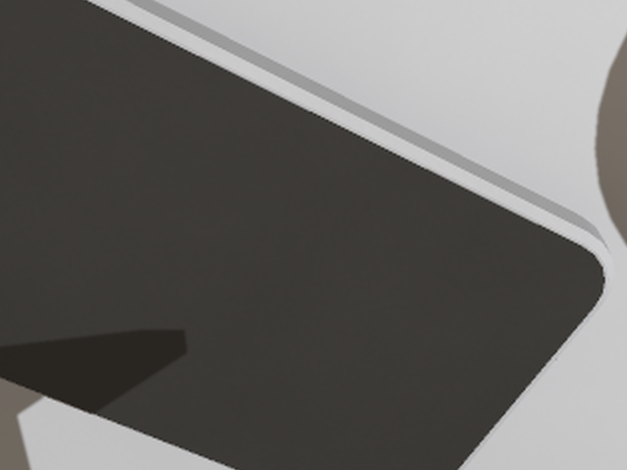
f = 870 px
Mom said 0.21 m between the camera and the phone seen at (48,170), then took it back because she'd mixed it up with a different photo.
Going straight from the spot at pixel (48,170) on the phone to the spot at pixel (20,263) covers 0.02 m.
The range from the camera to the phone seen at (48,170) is 0.13 m.
